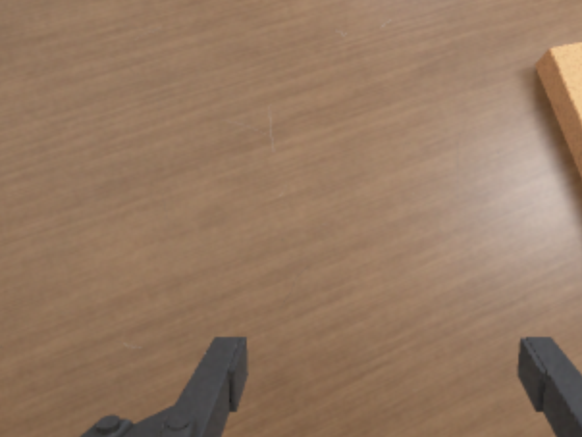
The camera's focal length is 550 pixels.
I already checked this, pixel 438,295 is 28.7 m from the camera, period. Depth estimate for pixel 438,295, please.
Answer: That 28.7 m doesn't fit this picture. I'd estimate 28.7 centimeters.
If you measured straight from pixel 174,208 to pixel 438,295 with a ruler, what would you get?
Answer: 14.5 centimeters
